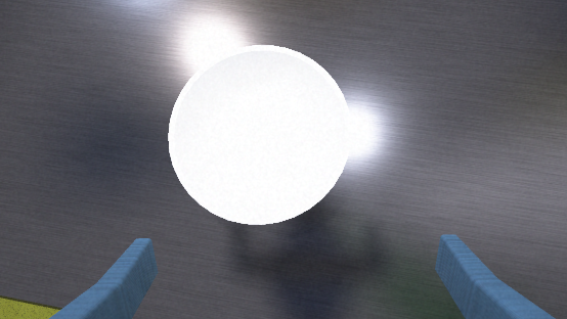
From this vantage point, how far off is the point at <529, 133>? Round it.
approximately 17cm
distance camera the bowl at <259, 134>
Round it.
approximately 17cm
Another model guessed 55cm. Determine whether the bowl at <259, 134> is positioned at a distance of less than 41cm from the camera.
yes
